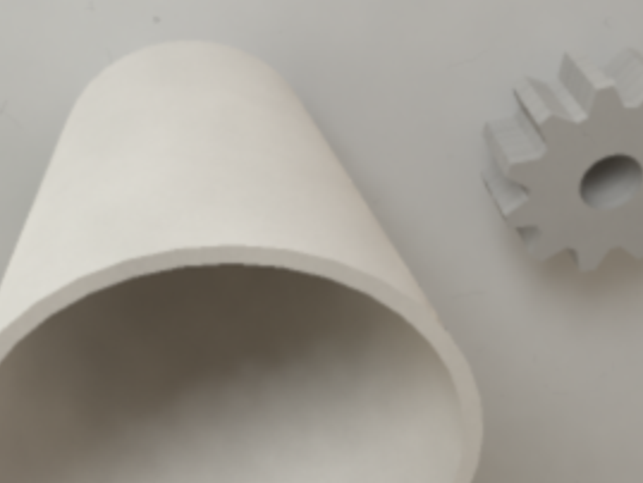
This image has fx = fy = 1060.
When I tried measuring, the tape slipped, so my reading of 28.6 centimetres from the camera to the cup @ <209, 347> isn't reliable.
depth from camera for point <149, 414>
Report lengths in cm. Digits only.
22
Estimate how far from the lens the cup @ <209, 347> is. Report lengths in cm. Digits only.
23.9
